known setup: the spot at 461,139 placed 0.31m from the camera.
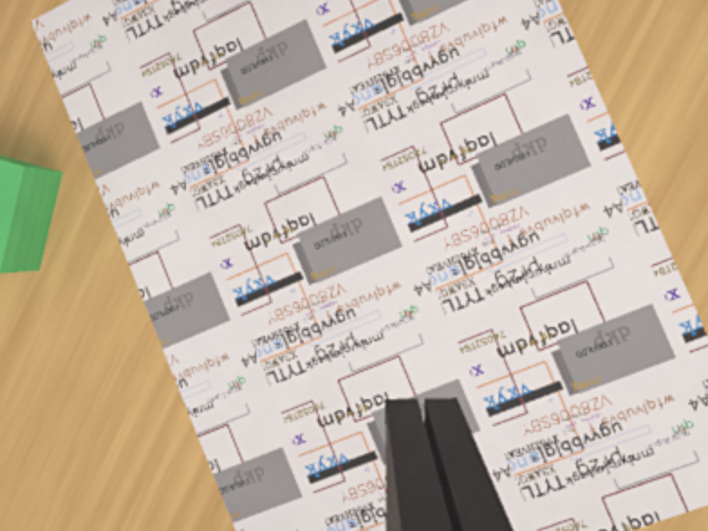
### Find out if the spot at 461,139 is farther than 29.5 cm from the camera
Yes

